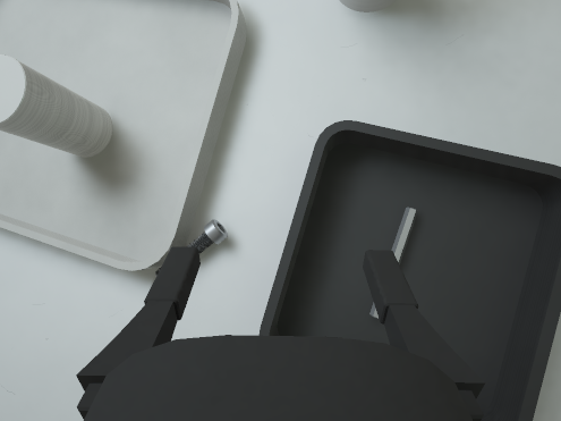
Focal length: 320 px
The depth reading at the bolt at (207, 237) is 0.249 meters.
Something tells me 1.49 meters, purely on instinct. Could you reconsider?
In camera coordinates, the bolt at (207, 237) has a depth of 0.249 meters.
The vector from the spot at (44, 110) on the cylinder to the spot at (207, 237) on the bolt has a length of 0.145 meters.
